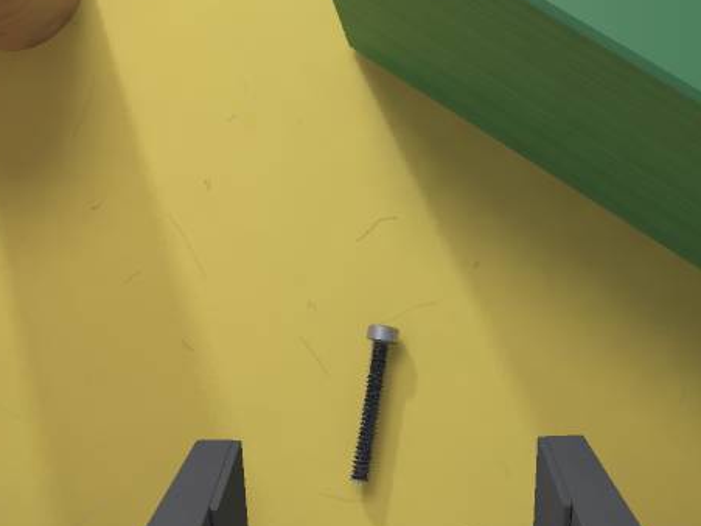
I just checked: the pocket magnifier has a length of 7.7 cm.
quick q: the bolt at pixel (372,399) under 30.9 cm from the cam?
yes
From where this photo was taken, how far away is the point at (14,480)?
21.2 cm
